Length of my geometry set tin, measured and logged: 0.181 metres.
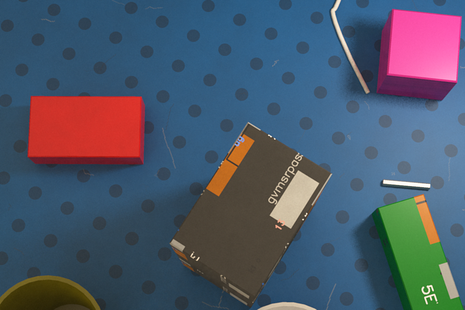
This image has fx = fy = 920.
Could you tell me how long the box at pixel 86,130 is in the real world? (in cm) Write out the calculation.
Depth: about 75.6 cm
Edges: (29, 129), (144, 130)
Span in pixels = sqrt((144 - 29)^2 + (130 - 129)^2) = 115 px
Physical span = depth * span in pixels / focal length = 75.6 * 115 / 920 = 9.4 cm
